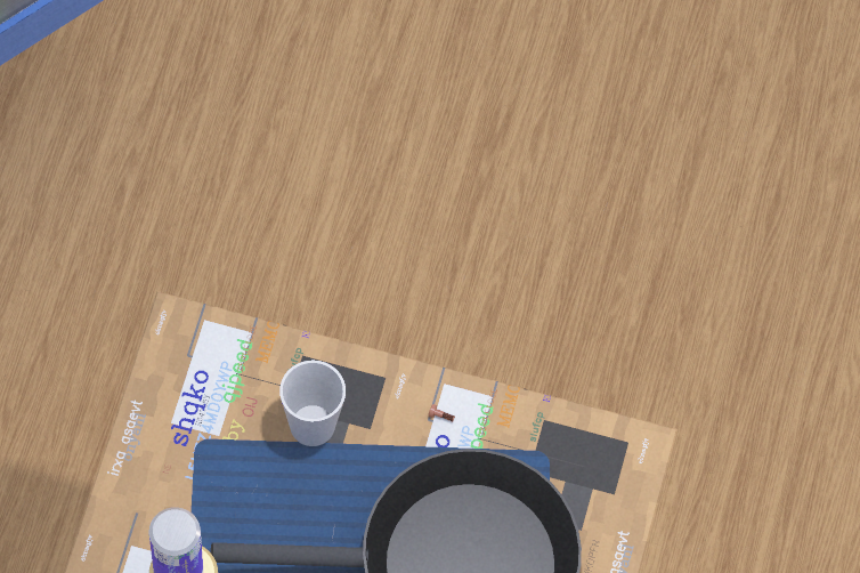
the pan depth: 3.87 meters
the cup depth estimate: 3.93 meters
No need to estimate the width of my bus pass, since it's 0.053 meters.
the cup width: 0.07 meters
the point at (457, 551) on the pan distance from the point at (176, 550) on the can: 0.42 meters
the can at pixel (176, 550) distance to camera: 3.58 meters
